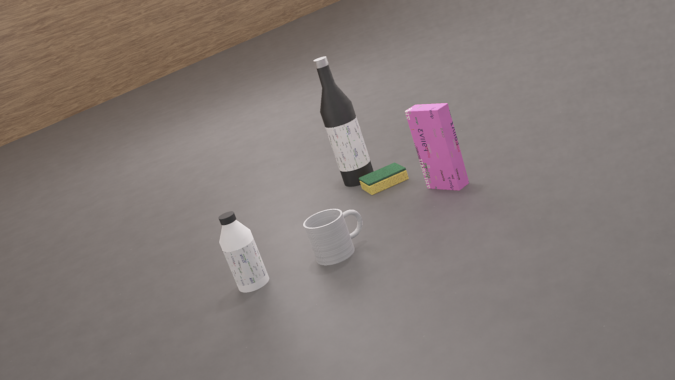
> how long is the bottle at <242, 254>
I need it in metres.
0.15
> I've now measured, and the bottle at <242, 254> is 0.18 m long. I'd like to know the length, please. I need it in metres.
0.18
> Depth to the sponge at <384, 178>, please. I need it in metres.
1.8
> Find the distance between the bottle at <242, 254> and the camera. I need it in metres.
1.48
